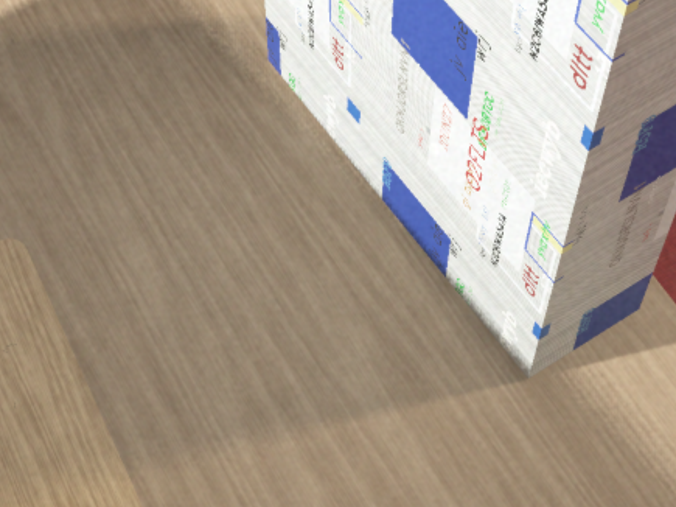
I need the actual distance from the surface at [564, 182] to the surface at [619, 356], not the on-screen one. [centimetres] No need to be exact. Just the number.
15
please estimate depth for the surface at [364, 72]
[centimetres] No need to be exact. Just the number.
61
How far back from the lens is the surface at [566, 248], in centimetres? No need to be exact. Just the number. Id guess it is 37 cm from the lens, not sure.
53
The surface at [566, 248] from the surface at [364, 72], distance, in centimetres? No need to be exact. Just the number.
13
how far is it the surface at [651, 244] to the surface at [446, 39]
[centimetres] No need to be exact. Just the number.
12
